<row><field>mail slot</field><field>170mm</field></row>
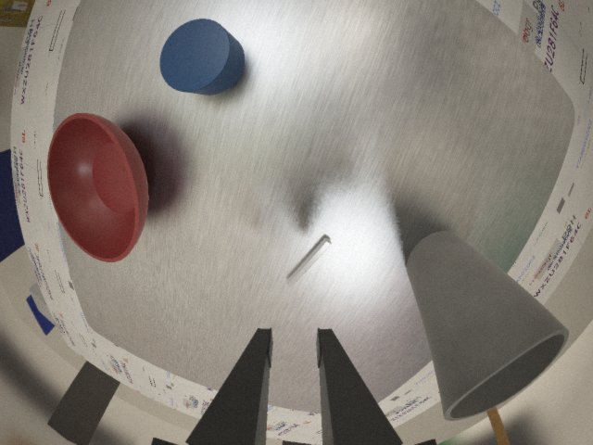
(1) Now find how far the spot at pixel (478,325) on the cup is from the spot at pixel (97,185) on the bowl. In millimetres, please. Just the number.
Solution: 248
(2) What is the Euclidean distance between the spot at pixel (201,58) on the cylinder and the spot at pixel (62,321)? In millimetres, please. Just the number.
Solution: 486
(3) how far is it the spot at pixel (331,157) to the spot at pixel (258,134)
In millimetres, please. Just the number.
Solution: 42
